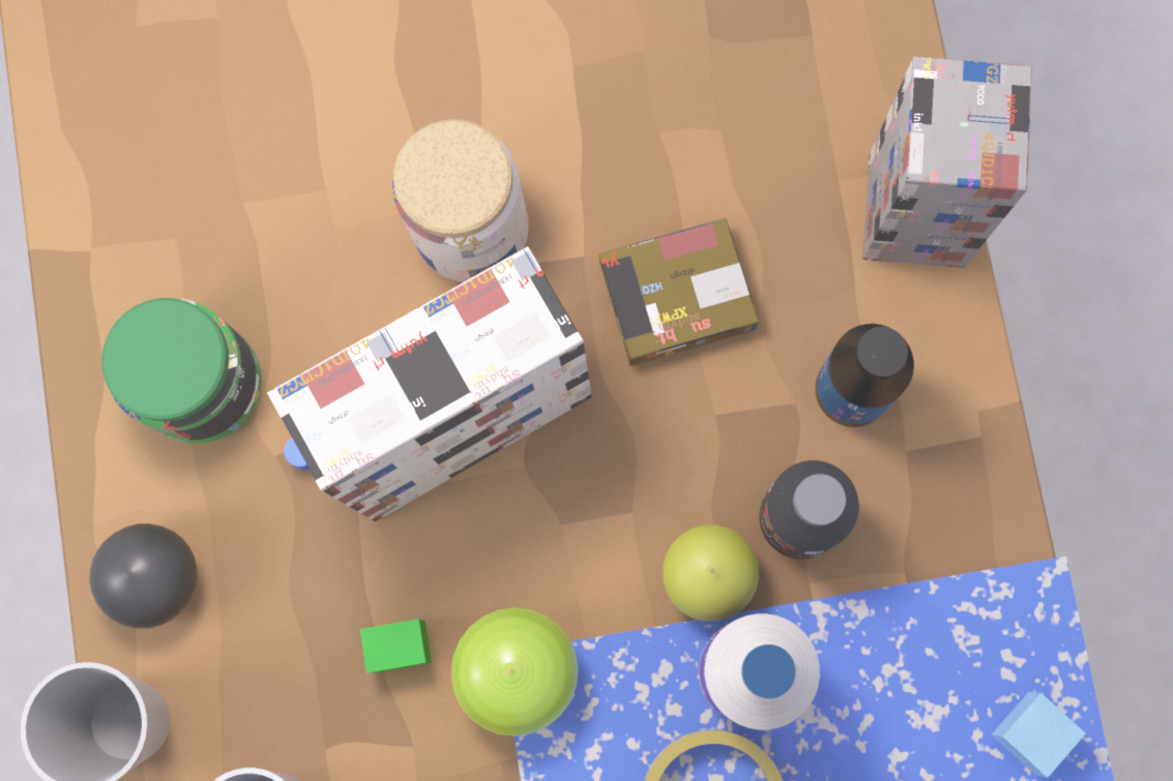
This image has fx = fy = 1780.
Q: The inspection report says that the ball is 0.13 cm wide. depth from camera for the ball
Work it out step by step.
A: 0.13 cm can't be right, so I'll go by the picture.
Real span: about 6.5 cm
Edge pixels: (96, 599), (192, 551)
Apparent span = sqrt((192 - 96)^2 + (599 - 551)^2) = 107 px
Distance = focal length * real span / apparent span = 1780 * 6.5 / 107 = 108.1 cm
